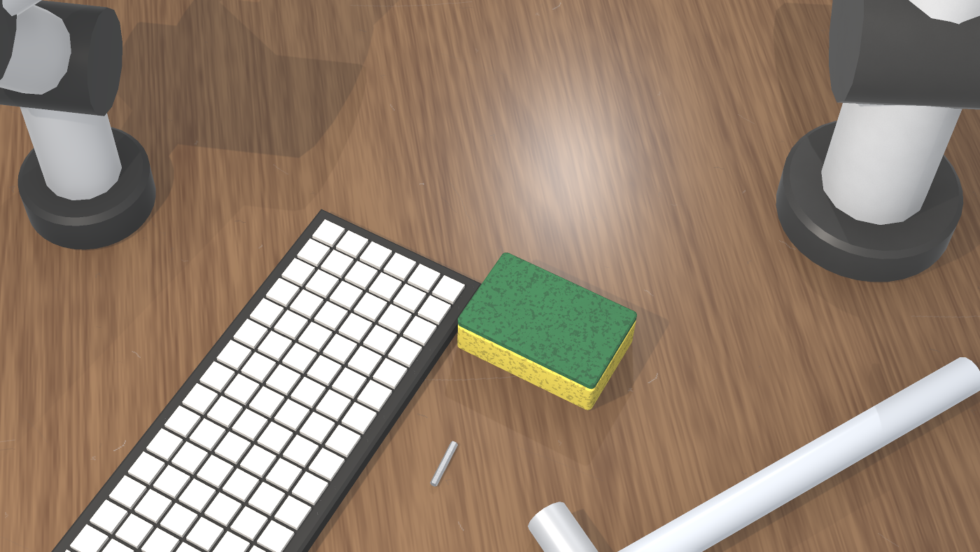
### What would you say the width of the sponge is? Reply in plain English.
Measured across, the sponge comes to 71 mm.

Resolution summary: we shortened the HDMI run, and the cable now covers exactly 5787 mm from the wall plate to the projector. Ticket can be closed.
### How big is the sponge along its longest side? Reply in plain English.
The true length of the sponge, not its pixel size, is 104 mm.

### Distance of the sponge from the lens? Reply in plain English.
The z-distance from the camera to the sponge is 987 mm.

